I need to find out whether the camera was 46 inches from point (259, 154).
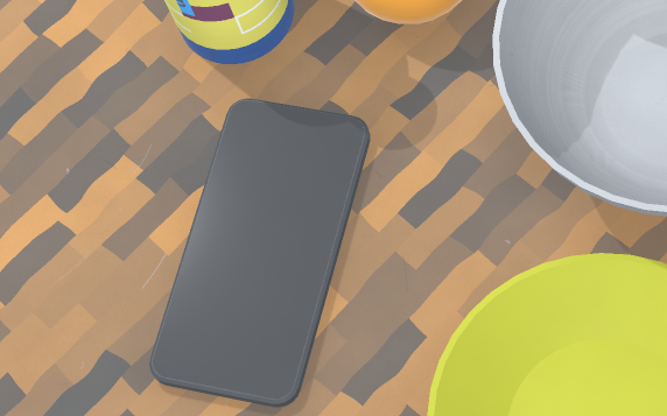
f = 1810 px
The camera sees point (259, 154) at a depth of 34.3 inches.
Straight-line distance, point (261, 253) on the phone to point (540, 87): 6 inches.
